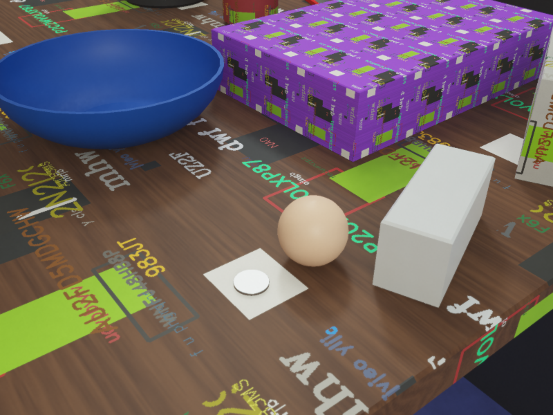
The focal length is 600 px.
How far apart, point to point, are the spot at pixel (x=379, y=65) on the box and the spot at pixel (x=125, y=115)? 19.2 cm.
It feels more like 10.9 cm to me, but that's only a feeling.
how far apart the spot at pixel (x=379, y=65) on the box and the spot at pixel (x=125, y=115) 19.2 cm.
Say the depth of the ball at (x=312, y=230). 31.6 cm.
